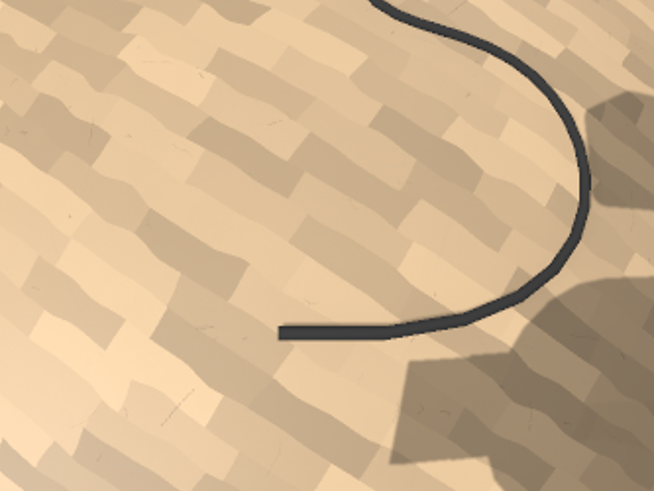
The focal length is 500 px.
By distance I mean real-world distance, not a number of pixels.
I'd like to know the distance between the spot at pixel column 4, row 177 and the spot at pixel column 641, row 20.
23.1 cm.
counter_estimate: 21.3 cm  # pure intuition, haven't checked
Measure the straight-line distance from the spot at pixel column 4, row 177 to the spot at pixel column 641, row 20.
23.1 cm.
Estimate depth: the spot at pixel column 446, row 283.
13.1 cm.
